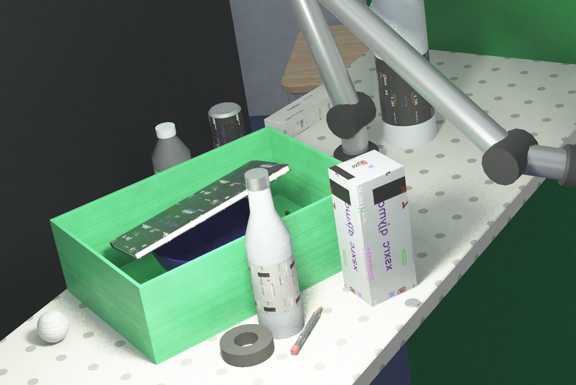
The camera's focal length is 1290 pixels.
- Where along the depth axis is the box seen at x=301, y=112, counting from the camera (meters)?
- Looks like 2.23 meters.
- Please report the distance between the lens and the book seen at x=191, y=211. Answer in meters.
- That's 1.78 meters.
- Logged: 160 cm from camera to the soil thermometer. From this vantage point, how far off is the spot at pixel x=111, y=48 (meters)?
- About 2.44 meters.
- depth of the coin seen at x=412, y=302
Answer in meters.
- Roughly 1.73 meters.
